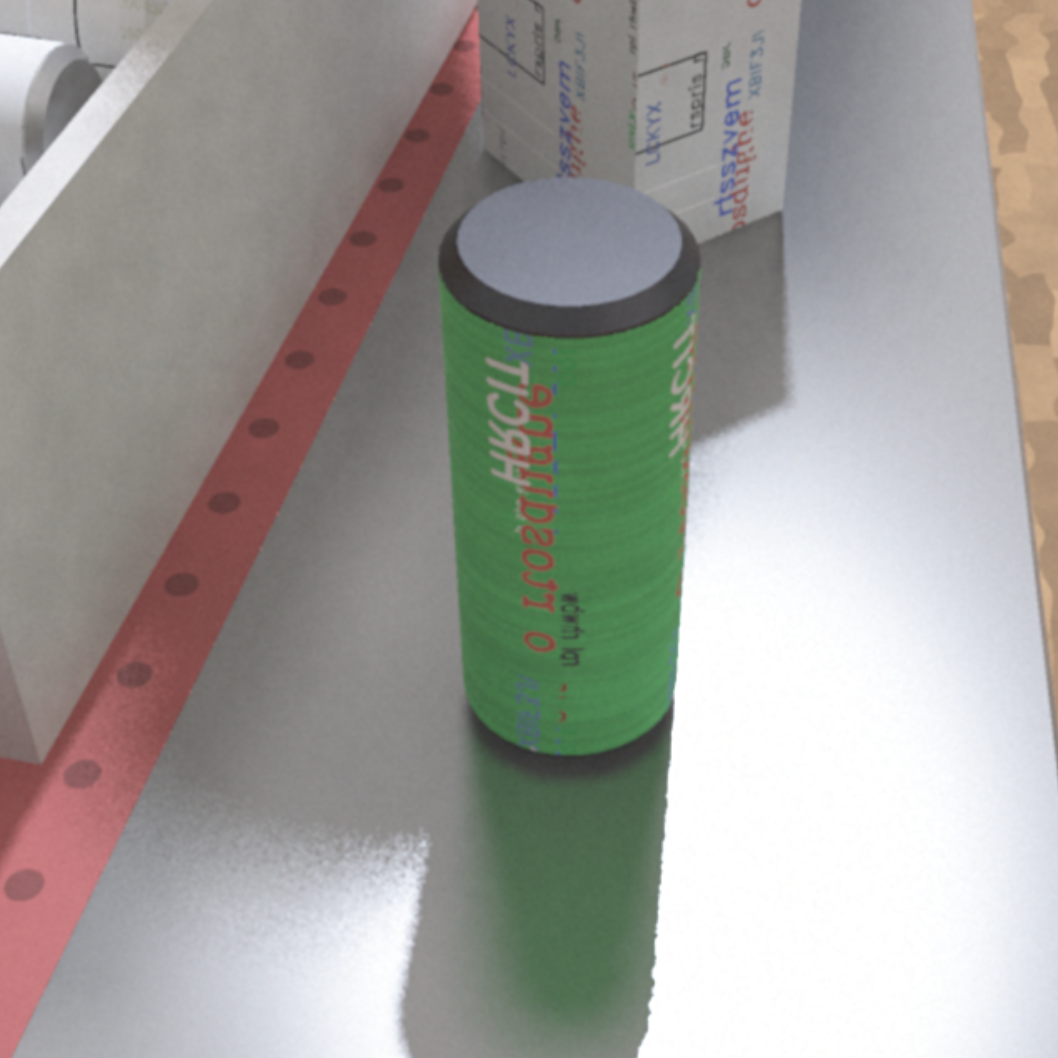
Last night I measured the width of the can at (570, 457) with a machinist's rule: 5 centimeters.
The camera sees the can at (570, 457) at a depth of 37 centimeters.
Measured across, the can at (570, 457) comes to 5 centimeters.
